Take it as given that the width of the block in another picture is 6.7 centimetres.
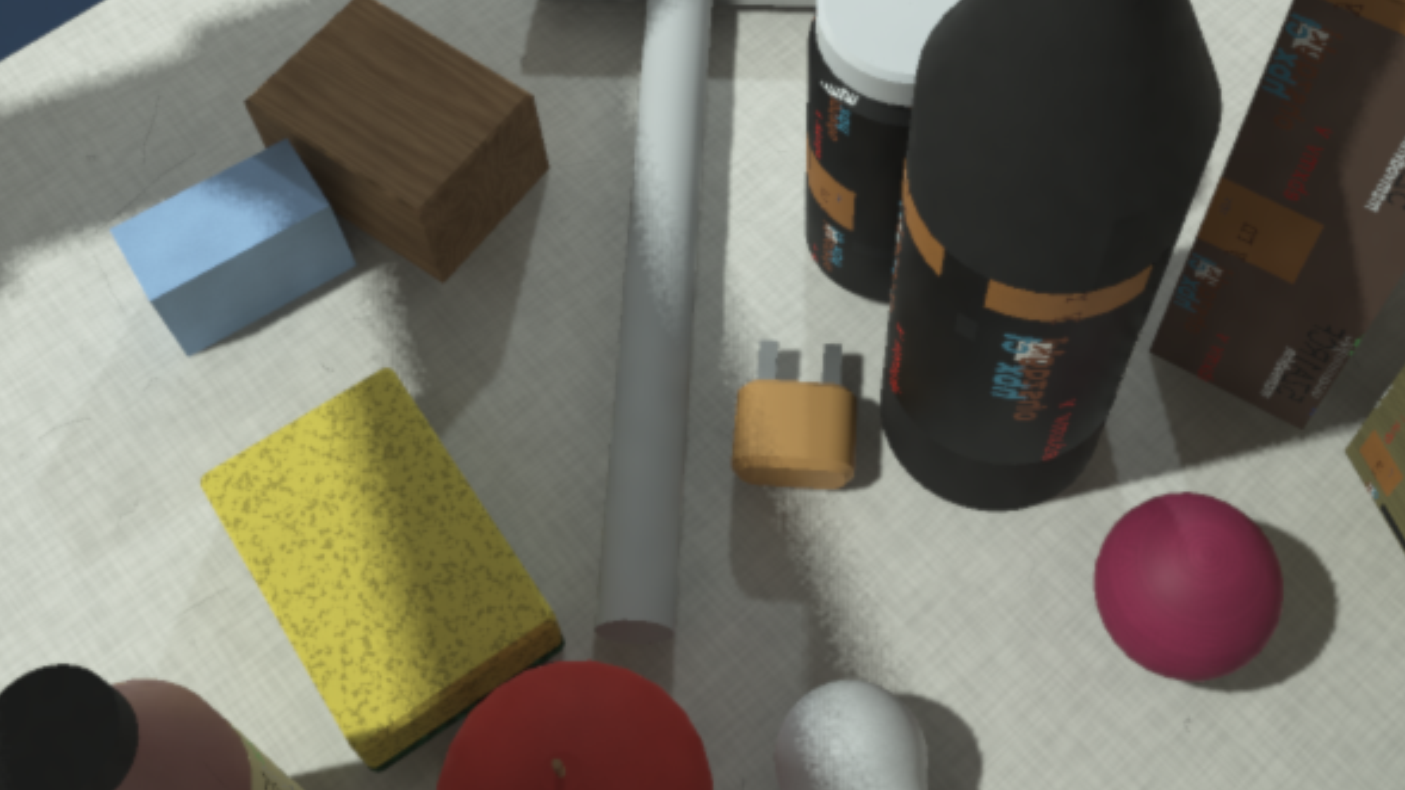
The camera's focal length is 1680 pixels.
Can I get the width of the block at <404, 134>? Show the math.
Distance ~ 59.7 cm
Edges: (310, 40), (501, 216)
Size in the image = sqrt((501 - 310)**2 + (216 - 40)**2) = 260 px
Actual size = distance * size in the image / focal length = 59.7 * 260 / 1680 = 9.2 cm
